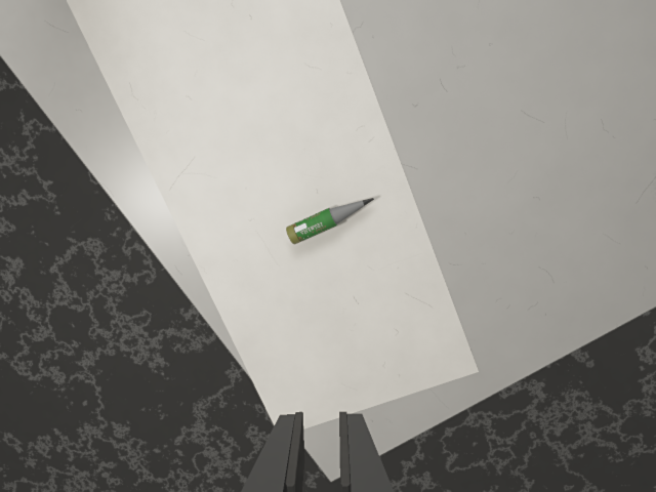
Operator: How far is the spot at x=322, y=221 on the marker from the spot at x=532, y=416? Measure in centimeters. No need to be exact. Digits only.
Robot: 131
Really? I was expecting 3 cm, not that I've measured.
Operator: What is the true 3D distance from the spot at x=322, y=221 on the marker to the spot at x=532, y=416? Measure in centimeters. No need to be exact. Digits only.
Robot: 131
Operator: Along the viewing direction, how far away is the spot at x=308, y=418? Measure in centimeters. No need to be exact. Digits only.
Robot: 49
